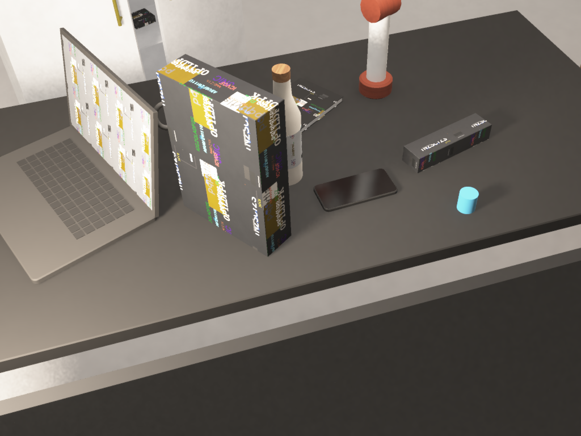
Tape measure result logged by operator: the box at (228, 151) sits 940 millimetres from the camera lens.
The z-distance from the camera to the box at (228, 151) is 940 millimetres.
